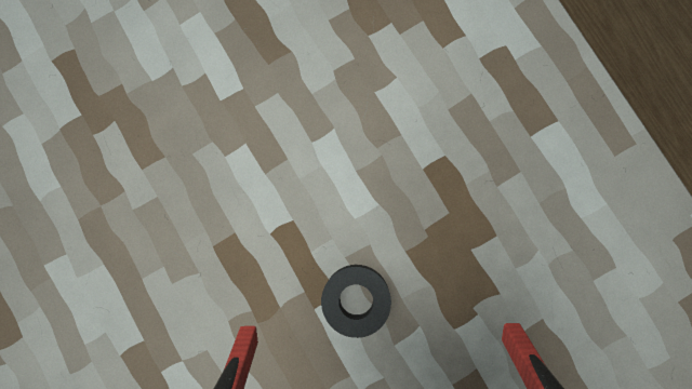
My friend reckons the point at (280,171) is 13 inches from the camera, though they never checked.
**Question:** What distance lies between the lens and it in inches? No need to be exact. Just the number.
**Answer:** 15

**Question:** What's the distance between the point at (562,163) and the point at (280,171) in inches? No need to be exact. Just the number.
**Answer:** 11

